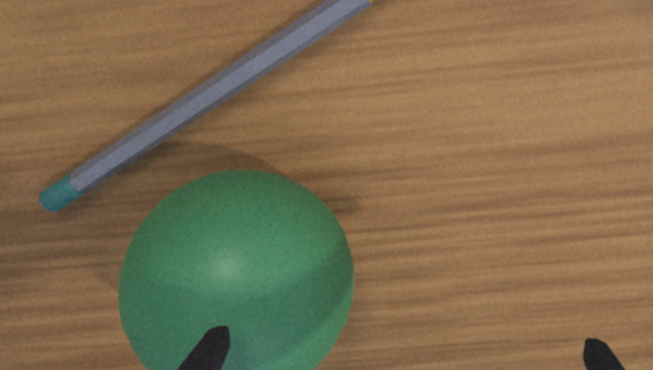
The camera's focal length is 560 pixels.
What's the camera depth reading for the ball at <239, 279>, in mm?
121 mm
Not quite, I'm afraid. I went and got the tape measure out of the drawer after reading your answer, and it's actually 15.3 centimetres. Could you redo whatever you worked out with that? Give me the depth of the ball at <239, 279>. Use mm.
153 mm
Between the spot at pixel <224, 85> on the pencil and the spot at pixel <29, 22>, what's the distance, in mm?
69 mm
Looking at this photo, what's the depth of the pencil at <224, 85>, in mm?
188 mm
